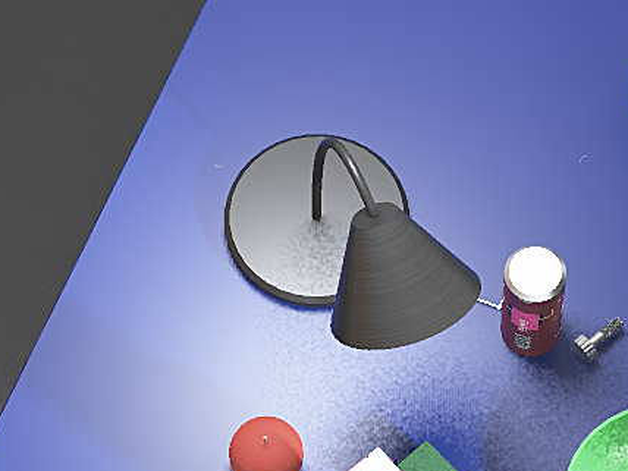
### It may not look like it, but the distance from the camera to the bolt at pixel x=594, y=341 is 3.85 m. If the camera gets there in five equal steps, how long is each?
0.77 m

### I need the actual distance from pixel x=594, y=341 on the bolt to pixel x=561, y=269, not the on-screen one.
approximately 0.12 m

